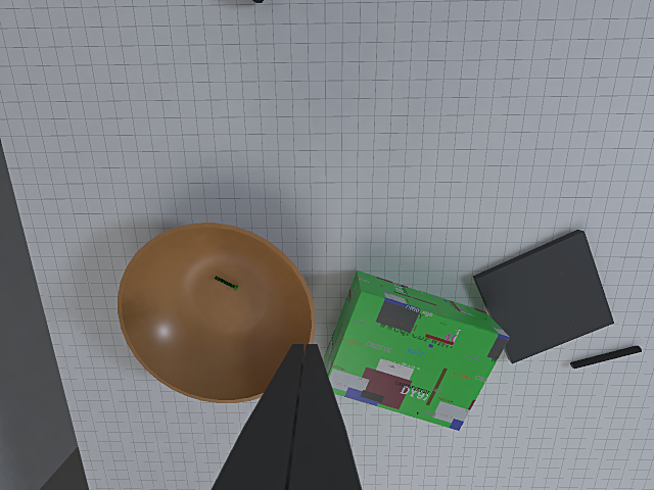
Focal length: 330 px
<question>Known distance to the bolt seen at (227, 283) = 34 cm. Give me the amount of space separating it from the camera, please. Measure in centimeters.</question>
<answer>34</answer>
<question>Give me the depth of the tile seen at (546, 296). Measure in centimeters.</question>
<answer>33.6</answer>
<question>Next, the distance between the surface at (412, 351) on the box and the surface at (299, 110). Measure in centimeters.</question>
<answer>24.8</answer>
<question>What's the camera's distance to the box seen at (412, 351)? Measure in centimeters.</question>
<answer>30.6</answer>
